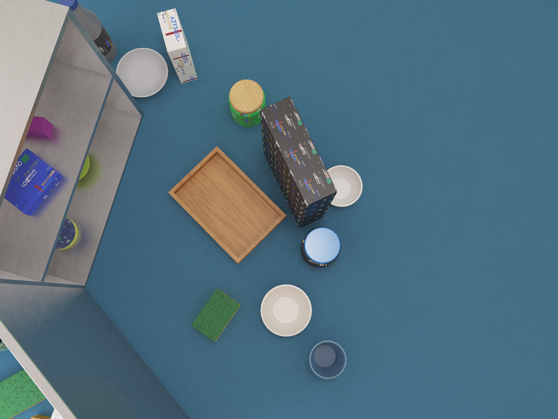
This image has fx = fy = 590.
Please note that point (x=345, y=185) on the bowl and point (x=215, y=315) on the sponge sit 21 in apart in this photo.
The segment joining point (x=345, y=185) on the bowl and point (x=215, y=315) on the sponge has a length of 21 in.
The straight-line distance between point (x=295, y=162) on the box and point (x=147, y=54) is 29 in.
